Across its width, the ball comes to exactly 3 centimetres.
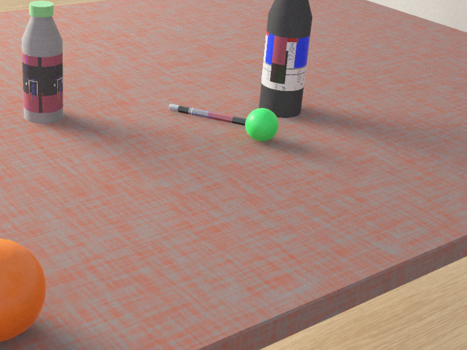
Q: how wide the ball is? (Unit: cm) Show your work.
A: Physical size ≈ 3.0 cm (as stated)
There's nothing to calculate: the width is 3.0 cm.
